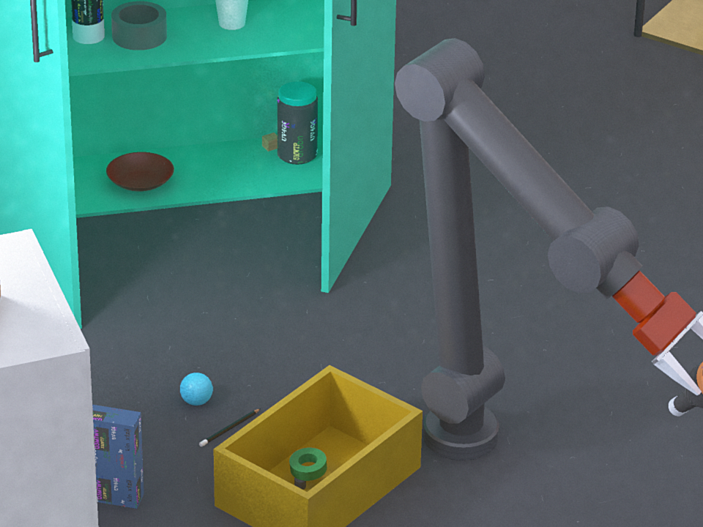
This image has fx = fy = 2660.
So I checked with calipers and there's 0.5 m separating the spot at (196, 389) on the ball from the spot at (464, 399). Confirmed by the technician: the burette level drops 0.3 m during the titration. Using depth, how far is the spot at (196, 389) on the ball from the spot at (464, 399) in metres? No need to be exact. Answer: 0.5 m
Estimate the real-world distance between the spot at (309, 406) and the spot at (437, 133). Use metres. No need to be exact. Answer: 0.6 m
